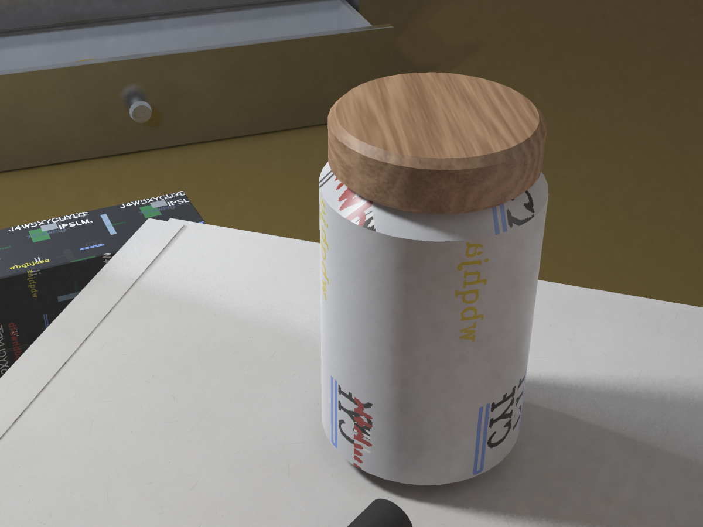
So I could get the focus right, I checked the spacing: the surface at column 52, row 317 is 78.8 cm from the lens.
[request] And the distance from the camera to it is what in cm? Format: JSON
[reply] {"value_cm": 78.8}
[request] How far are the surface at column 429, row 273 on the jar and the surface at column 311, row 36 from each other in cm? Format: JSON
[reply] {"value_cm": 137.8}
